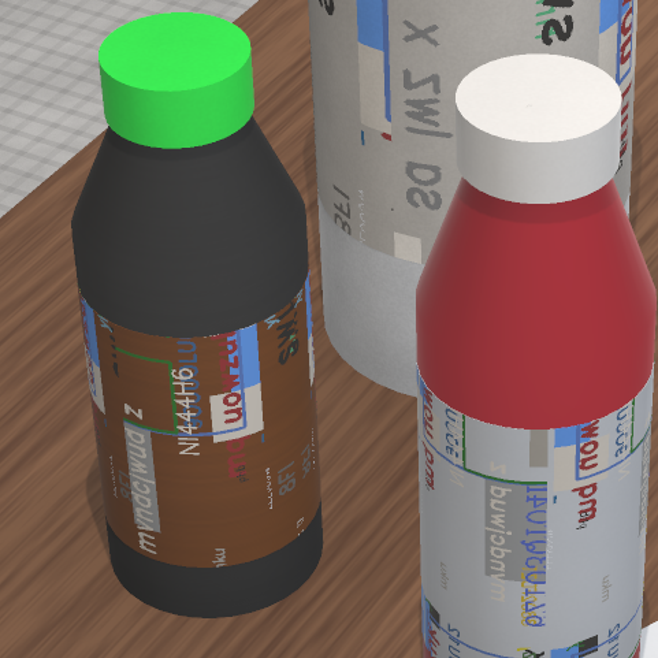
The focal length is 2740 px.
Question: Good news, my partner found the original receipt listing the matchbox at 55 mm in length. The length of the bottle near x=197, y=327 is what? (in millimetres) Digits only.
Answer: 135

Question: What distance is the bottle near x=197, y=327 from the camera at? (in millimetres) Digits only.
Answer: 553

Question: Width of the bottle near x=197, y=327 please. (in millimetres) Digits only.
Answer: 47

